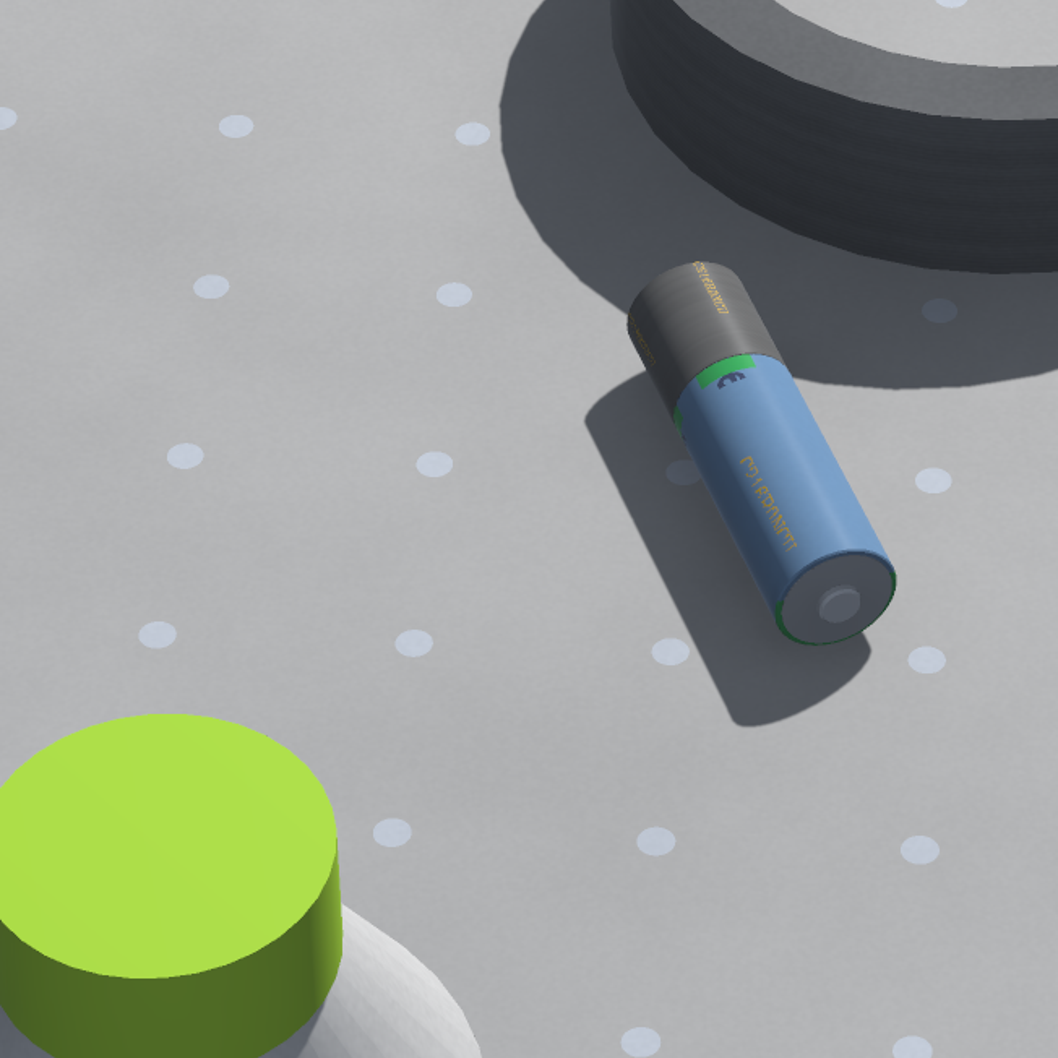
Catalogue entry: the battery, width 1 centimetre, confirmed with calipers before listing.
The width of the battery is 1 centimetre.
